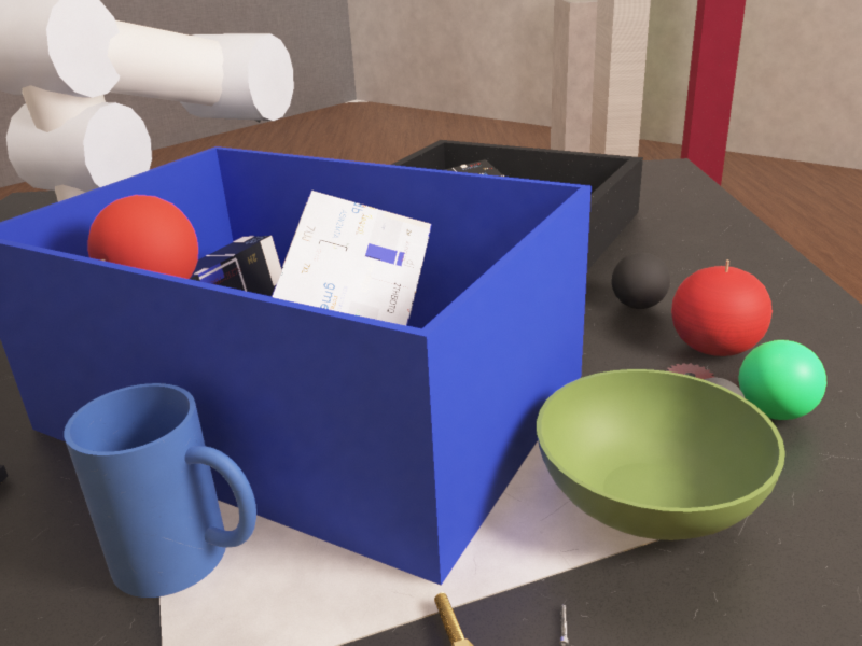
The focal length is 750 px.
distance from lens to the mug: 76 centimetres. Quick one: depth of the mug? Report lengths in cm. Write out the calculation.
Distance = 76.0 cm, as given
There's nothing to calculate: the depth is 76.0 cm.
